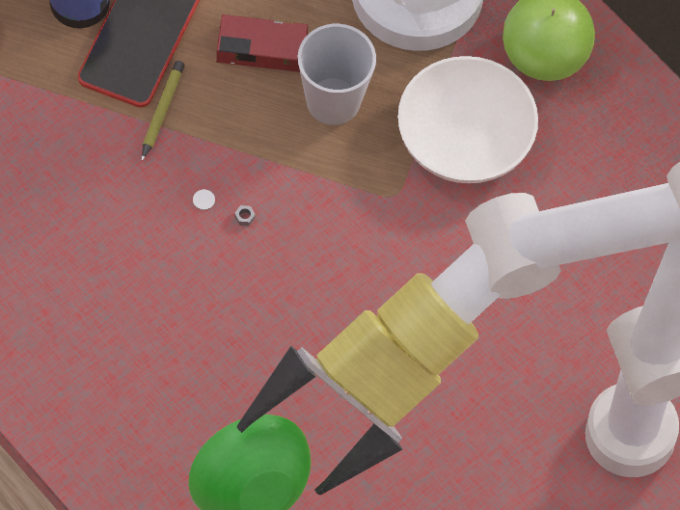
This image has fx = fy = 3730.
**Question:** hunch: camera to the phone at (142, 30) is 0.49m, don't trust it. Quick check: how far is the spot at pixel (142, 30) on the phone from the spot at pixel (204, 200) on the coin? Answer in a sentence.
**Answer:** The Euclidean distance from the spot at pixel (142, 30) on the phone to the spot at pixel (204, 200) on the coin measures 0.18m.

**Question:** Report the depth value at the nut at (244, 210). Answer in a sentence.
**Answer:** The depth of the nut at (244, 210) is 3.37m.

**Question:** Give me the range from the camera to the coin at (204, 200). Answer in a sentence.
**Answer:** Seen from the camera, the coin at (204, 200) lies at a depth of 3.38m.

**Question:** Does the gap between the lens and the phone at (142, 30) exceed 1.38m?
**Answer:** yes

